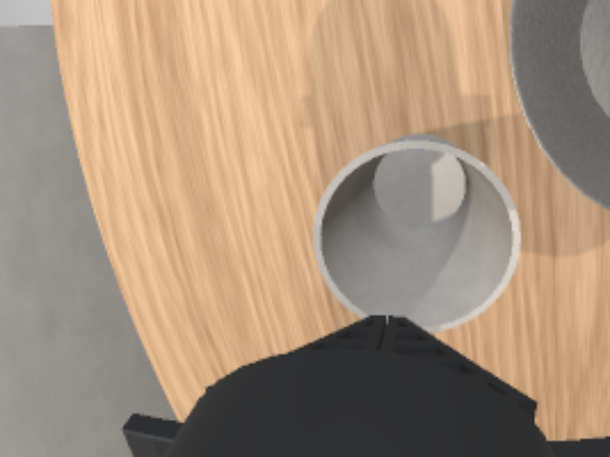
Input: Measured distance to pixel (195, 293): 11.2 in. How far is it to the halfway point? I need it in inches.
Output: 5.6 in
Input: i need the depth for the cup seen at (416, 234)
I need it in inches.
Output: 9.1 in
